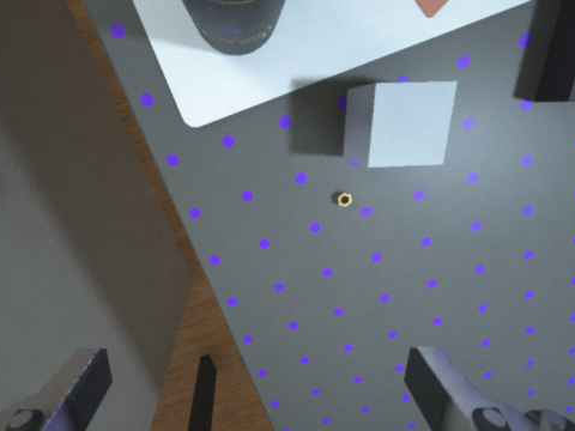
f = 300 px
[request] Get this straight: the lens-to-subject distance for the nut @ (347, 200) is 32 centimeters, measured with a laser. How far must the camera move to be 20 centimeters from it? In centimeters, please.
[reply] 12 centimeters.
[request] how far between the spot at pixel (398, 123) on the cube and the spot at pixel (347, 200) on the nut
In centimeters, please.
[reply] 9.9 centimeters.
